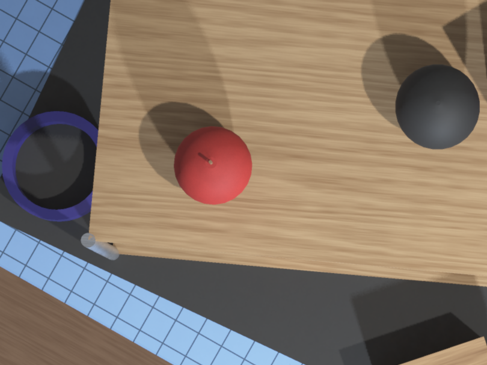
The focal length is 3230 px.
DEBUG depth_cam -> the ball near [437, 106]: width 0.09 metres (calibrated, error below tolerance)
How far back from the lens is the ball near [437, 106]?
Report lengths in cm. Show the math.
True span = 9.0 cm, as given
Edge pixels: (395, 106), (479, 106)
Apparent span = 479 - 395 = 84 px
Depth = focal length · true span / apparent span = 3230 · 9.0 / 84 = 346.1 cm
